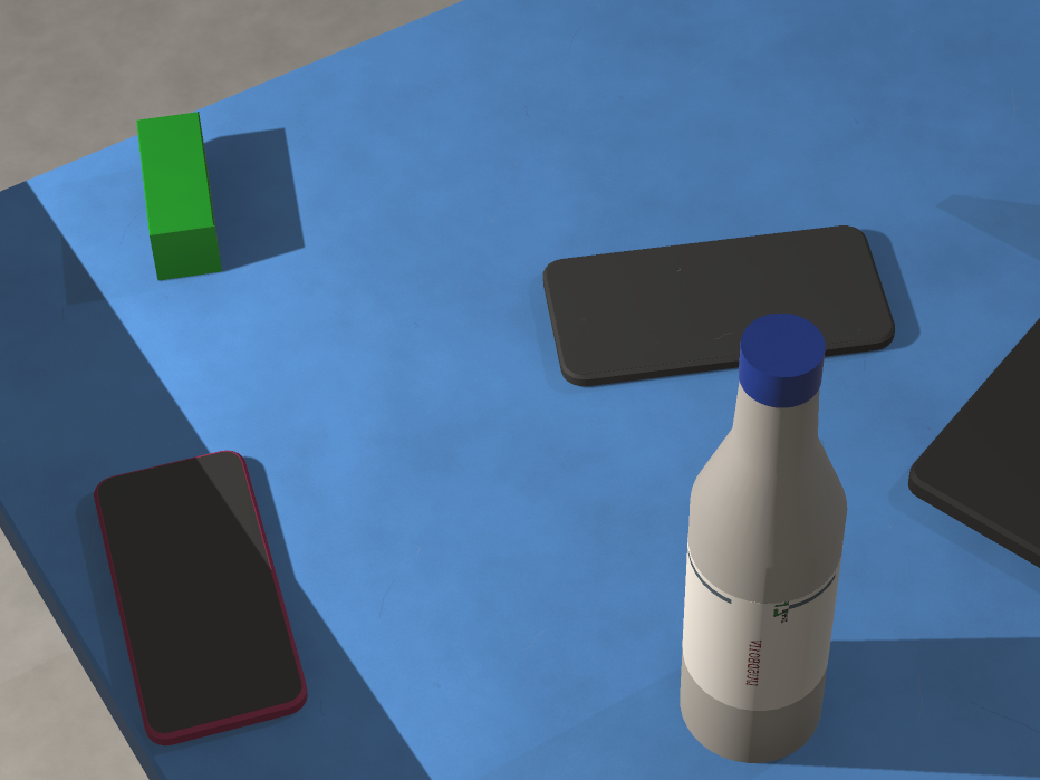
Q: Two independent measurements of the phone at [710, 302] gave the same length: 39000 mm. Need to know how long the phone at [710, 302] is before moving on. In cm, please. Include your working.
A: 39000 mm can't be right, so I'll go by the picture.
Distance from the camera ~ 120.0 cm
Edge pixels: (552, 325), (880, 284)
Size in the image = sqrt((880 - 552)**2 + (325 - 284)**2) = 331 px
Focal length ~ 2510 px
Actual size = distance from the camera * size in the image / focal length = 120.0 * 331 / 2510 = 15.8 cm
